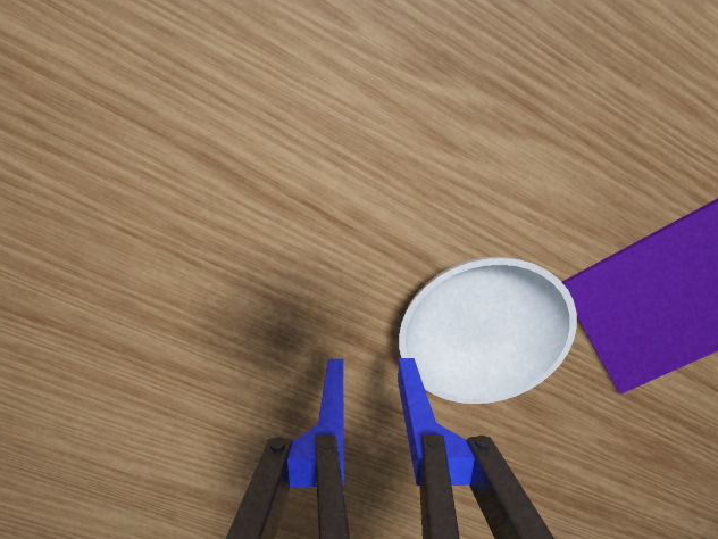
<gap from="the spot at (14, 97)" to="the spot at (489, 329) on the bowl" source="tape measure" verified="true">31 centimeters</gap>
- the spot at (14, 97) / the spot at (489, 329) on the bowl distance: 31 centimeters
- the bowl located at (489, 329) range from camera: 28 centimeters
